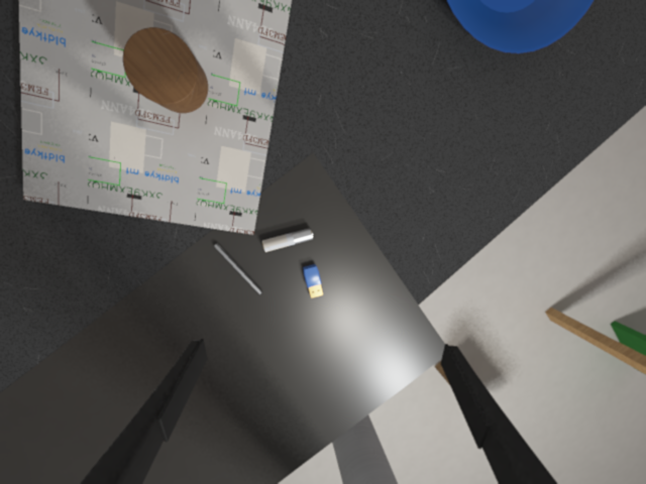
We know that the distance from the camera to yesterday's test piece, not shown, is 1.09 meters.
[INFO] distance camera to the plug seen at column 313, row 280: 0.28 meters
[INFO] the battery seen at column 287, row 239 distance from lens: 0.26 meters
